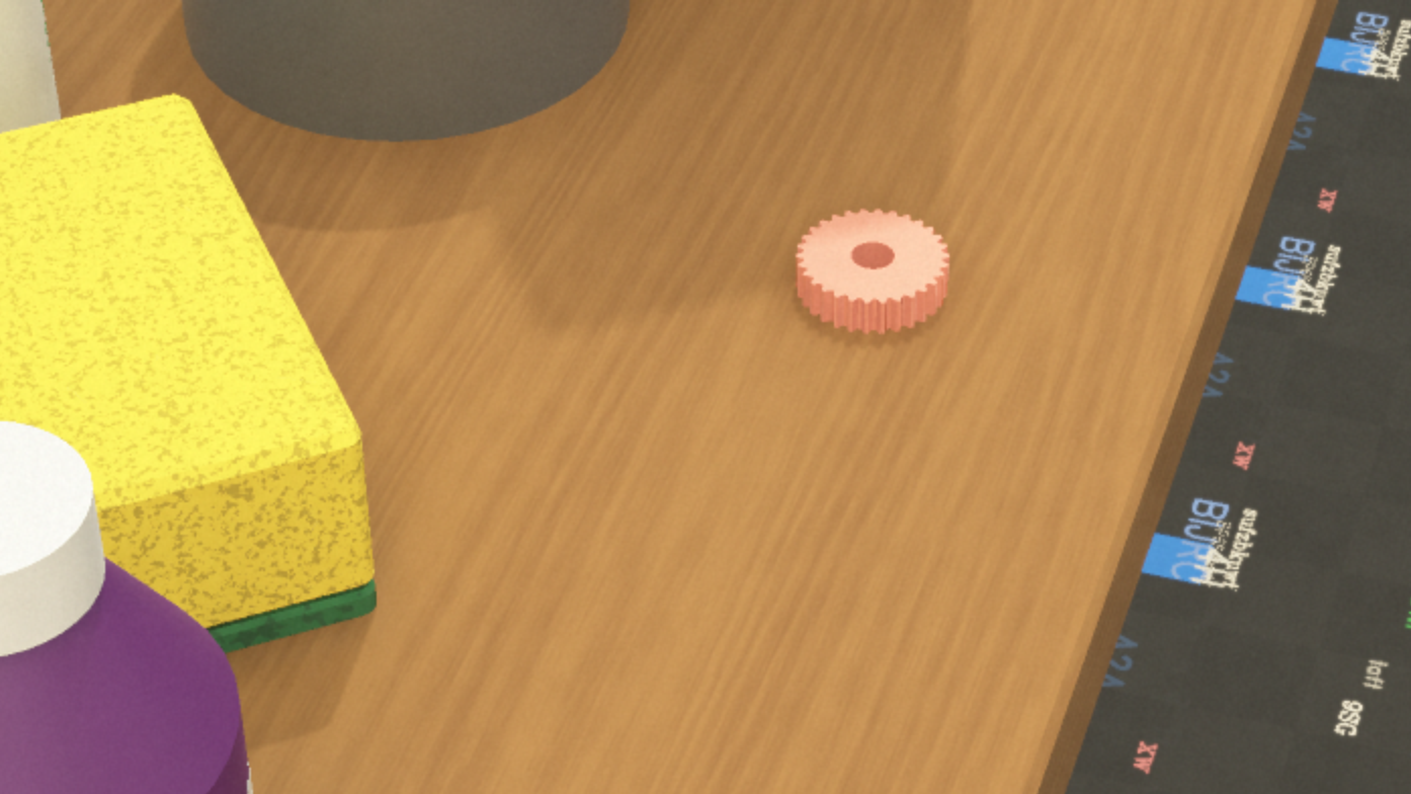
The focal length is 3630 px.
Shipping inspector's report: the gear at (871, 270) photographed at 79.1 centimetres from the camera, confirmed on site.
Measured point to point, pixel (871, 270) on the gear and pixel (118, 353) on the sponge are 17.3 centimetres apart.
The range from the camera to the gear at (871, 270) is 79.1 centimetres.
